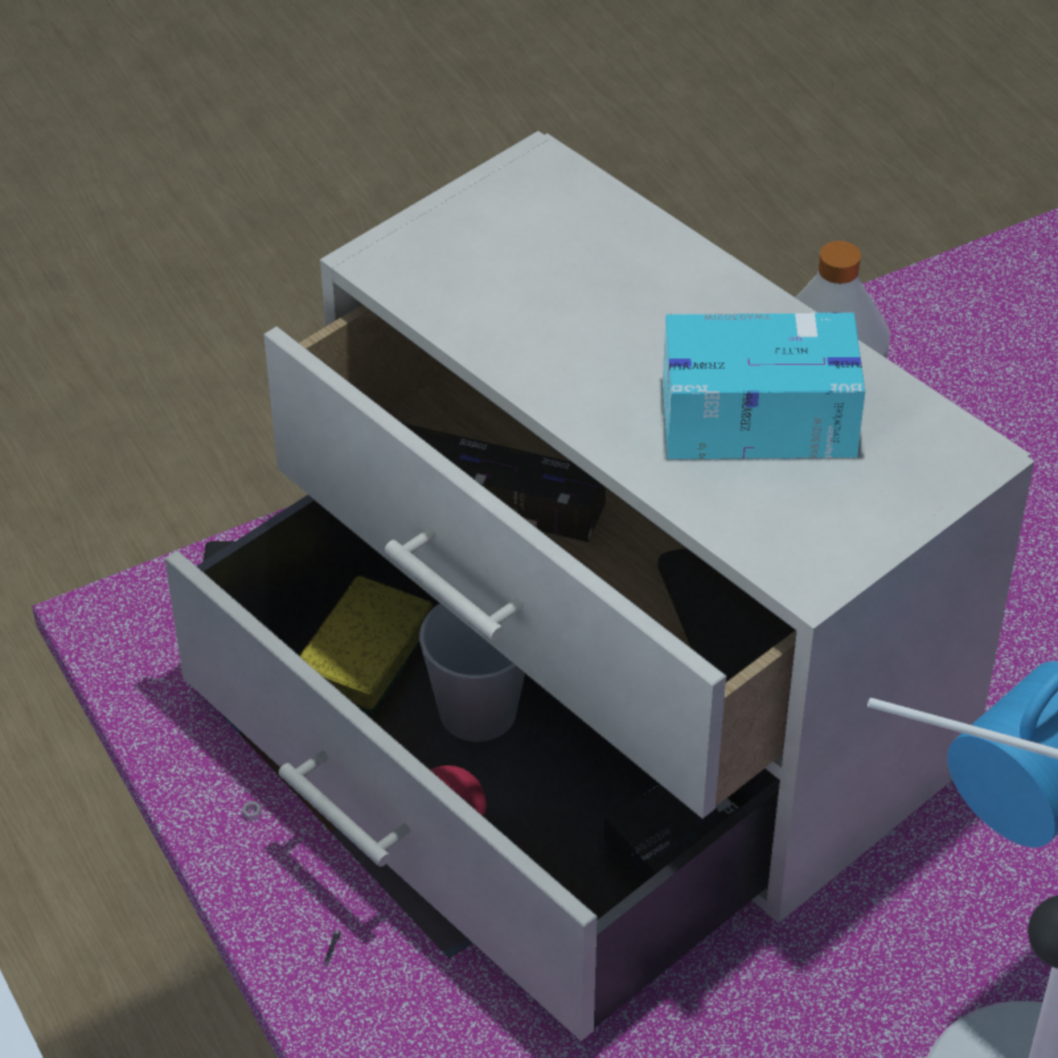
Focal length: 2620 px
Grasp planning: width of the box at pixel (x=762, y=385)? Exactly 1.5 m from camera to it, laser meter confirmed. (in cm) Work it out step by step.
Distance ≈ 150.0 cm (as stated)
Endpoints: (663, 386), (864, 384)
Size in pixels = √((864 − 663)² + (386 − 384)²) = 201 px
Physical size = distance × size in pixels / focal length = 150.0 × 201 / 2620 = 11.5 cm
